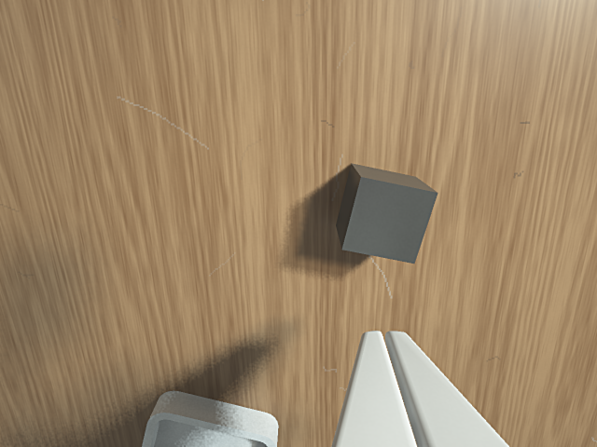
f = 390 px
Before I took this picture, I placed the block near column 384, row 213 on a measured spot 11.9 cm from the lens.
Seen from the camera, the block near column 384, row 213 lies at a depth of 11.9 cm.
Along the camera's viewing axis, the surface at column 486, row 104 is 13.1 cm out.
